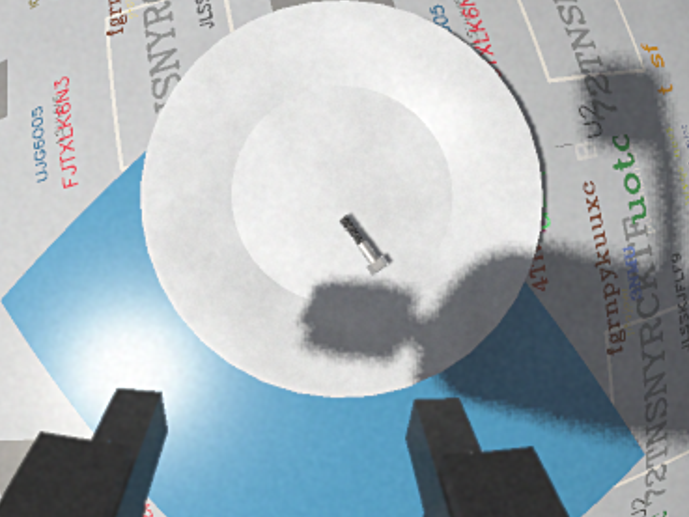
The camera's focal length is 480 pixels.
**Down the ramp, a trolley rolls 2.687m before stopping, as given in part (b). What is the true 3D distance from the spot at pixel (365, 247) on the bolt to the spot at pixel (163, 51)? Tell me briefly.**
0.142m

